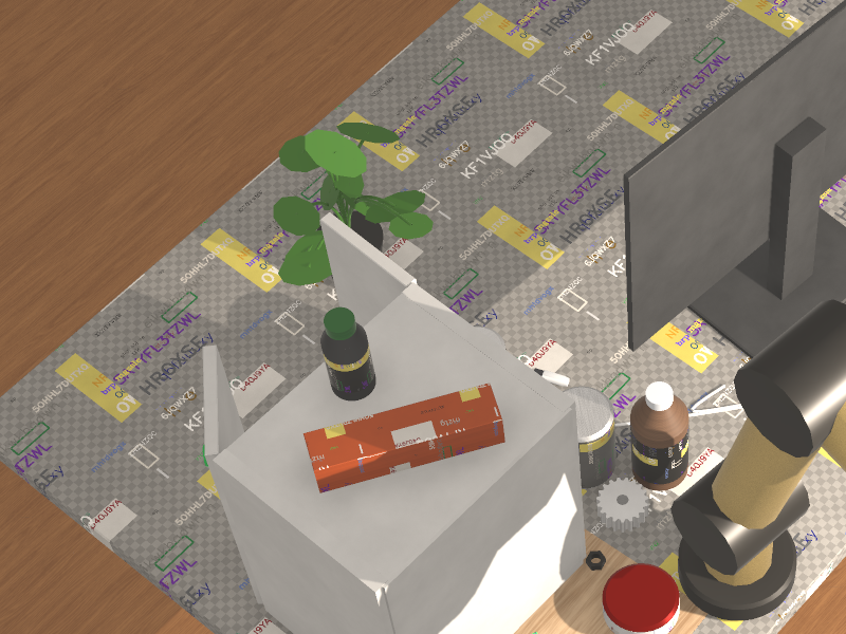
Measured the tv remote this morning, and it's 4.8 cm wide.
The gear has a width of 6 cm.
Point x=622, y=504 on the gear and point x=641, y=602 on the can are 15 cm apart.
